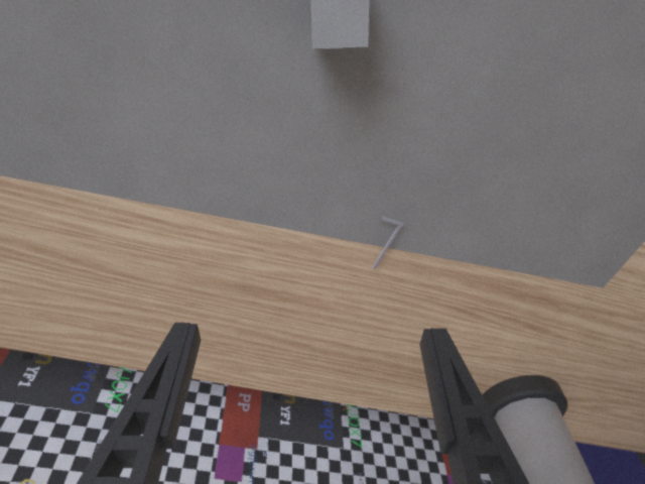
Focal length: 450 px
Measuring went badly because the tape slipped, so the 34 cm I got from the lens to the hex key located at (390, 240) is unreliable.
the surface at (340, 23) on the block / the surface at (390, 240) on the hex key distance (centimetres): 16.9
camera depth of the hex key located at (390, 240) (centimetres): 35
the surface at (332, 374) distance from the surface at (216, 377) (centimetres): 11.7
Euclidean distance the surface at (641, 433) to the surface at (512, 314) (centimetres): 31.5
